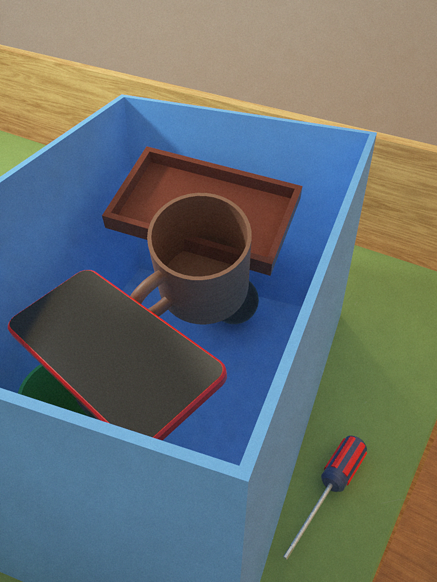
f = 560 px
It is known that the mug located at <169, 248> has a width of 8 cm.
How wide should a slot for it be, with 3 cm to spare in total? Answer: 11 cm.
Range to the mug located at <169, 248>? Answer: ~47 cm.
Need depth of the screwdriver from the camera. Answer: ~46 cm.
